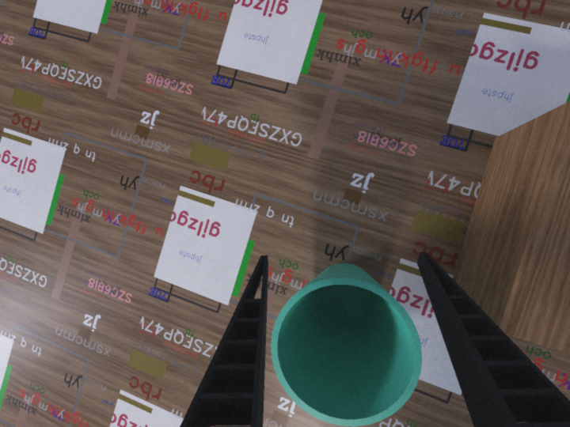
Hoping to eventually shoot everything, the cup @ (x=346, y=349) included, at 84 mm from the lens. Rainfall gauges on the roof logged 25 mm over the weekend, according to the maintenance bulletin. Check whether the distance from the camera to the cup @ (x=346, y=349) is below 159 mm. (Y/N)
N
